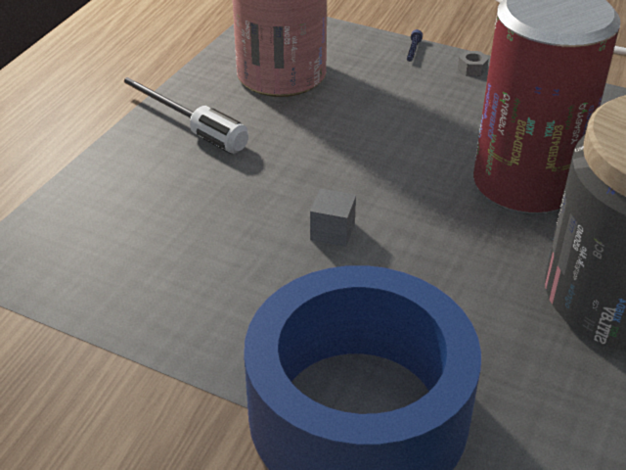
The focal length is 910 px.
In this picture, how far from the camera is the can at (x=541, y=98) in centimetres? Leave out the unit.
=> 49.6
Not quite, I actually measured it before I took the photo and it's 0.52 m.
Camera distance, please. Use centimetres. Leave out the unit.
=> 52
